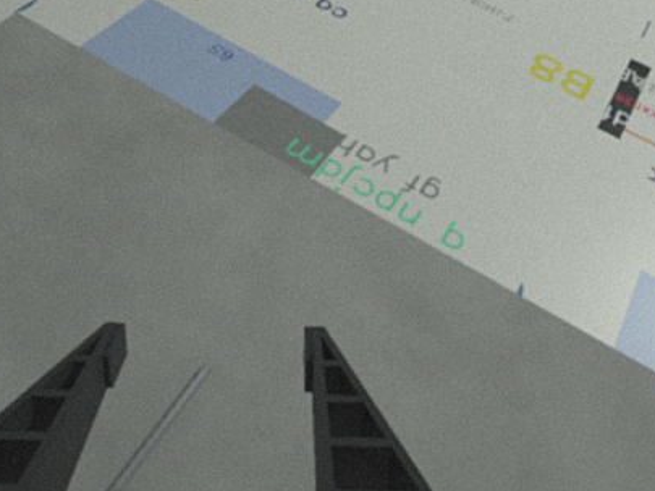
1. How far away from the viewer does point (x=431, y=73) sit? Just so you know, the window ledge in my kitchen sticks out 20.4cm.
The depth is 43.6cm.
